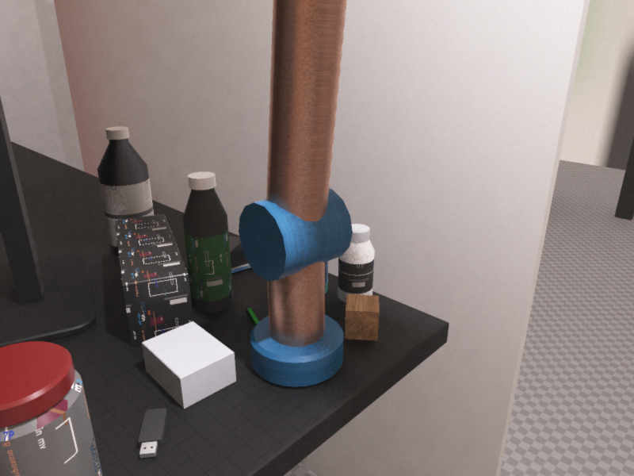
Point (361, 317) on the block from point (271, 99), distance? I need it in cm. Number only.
25.5
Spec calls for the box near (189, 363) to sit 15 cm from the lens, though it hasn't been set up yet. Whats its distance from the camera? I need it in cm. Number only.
45.4
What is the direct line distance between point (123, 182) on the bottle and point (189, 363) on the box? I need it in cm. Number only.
35.4
